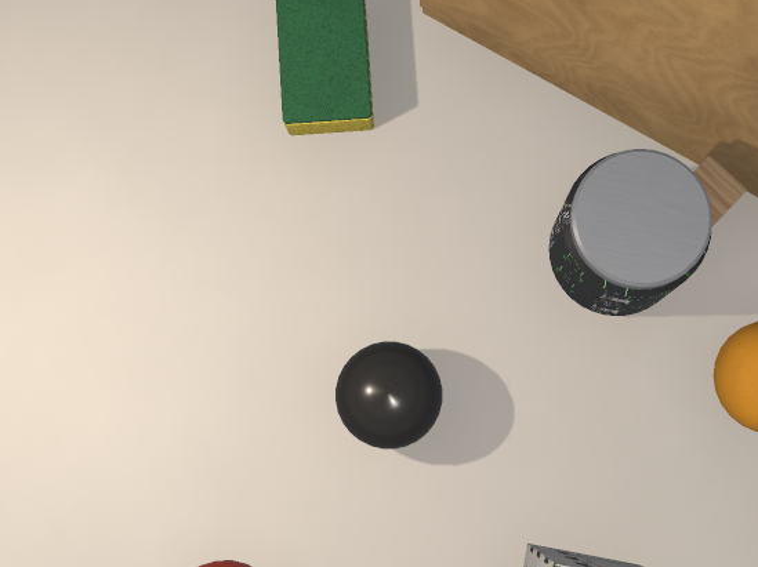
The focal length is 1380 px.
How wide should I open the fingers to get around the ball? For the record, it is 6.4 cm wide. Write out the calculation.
Real size = 6.4 cm (as stated)
So the width is 6.4 cm.
